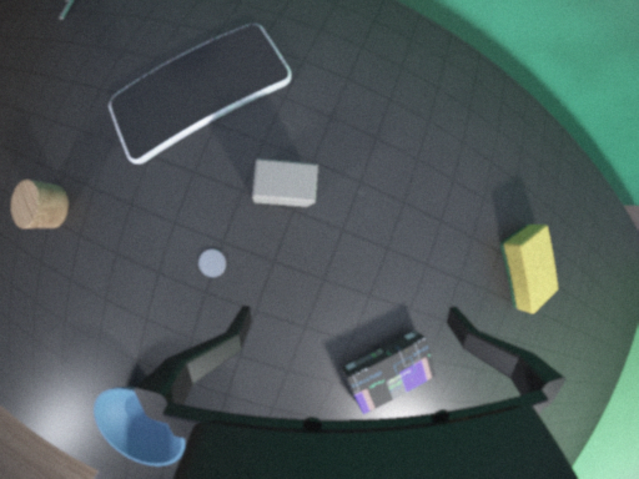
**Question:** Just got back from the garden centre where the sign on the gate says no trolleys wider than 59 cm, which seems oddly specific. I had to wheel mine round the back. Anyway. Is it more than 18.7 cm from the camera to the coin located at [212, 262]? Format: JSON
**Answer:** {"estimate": true}

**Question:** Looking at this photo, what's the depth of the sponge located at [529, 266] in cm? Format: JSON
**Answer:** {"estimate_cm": 24.8}

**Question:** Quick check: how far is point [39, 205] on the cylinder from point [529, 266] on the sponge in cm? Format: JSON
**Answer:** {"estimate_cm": 45.9}

